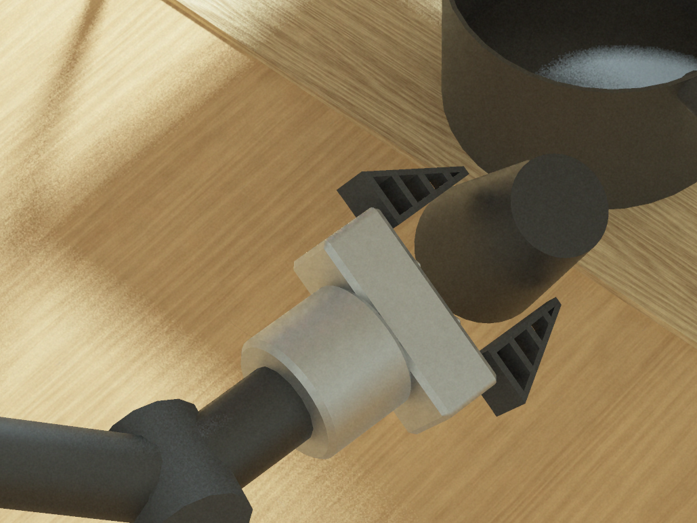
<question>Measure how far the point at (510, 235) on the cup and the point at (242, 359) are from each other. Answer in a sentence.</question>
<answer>Measured point to point, the point at (510, 235) on the cup and the point at (242, 359) are 0.15 meters apart.</answer>
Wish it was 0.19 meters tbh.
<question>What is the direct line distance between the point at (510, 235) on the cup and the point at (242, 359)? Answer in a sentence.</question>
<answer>A string stretched from the point at (510, 235) on the cup to the point at (242, 359) would measure 0.15 meters.</answer>
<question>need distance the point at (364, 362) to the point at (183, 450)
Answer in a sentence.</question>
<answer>The direct distance between the point at (364, 362) and the point at (183, 450) works out to 0.1 meters.</answer>
